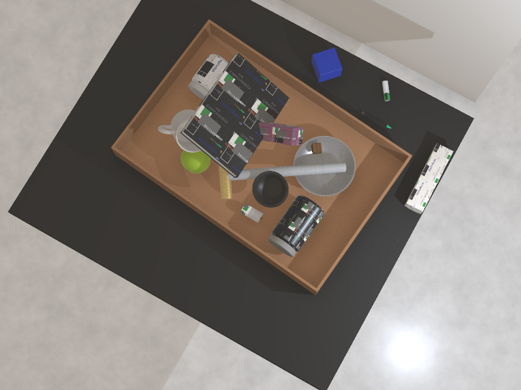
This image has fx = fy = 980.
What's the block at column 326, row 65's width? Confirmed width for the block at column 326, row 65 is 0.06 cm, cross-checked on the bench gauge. It looks closer to 0.06 m, so I'd double-check that 0.06 cm.
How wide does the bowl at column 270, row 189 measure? 0.09 m
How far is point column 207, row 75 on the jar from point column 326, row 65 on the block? 0.29 m
